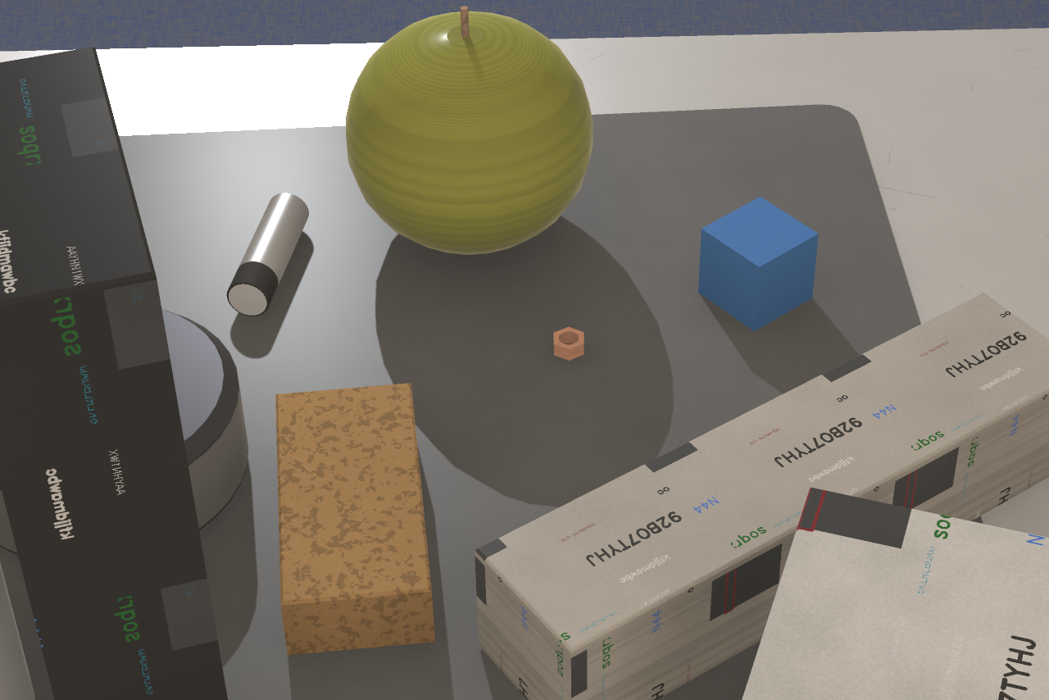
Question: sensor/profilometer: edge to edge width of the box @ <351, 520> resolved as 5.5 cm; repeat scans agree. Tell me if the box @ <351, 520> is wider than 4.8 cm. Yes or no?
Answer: yes

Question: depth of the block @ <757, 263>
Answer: roughly 89.5 cm

